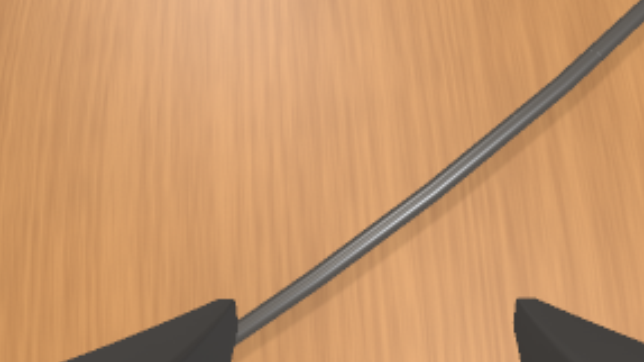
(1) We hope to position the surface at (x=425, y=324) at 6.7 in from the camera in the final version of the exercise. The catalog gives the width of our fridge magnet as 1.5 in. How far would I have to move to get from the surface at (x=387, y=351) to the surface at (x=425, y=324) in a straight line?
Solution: about 0.6 in
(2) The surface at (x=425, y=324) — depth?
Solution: about 7.7 in
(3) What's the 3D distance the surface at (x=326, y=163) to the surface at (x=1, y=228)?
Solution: about 5.2 in
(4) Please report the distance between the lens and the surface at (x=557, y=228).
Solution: about 7.6 in
